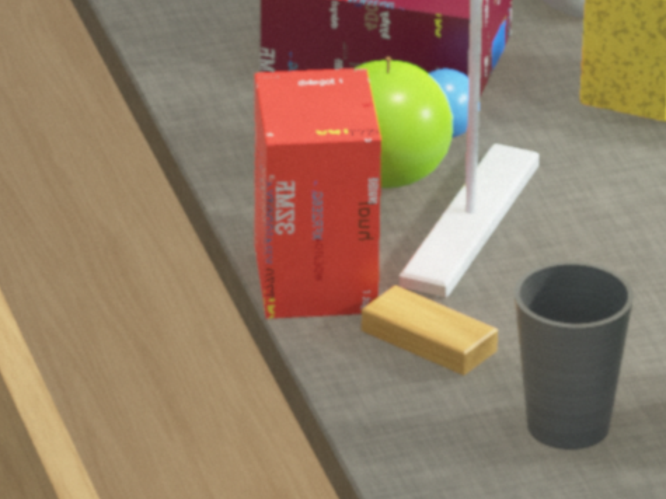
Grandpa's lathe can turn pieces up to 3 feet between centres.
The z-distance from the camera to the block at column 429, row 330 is 9.9 feet.
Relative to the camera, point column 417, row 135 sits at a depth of 10.3 feet.
